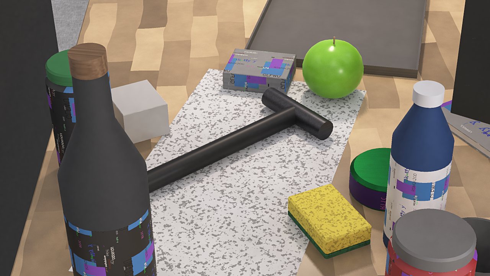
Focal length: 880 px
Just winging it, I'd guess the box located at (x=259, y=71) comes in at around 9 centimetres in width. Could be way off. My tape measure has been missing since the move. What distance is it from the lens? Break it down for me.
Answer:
Physical size ~ 9.6 cm
Opposite edges: (224, 68), (293, 75)
Size in the image = sqrt((293 - 224)**2 + (75 - 68)**2) = 69 px
Depth = focal length * physical size / size in the image = 880 * 9.6 / 69 = 122.4 cm
